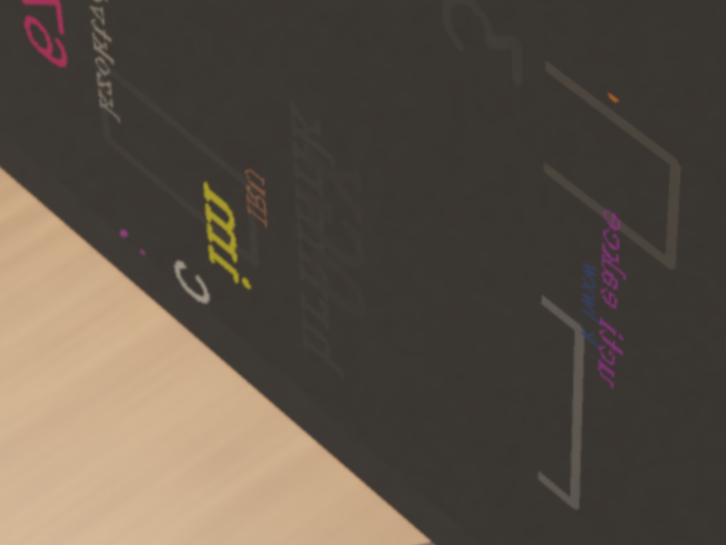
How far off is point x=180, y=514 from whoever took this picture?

78 cm

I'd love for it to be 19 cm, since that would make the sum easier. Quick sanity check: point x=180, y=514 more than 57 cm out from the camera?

yes

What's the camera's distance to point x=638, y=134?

47 cm

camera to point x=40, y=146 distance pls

62 cm

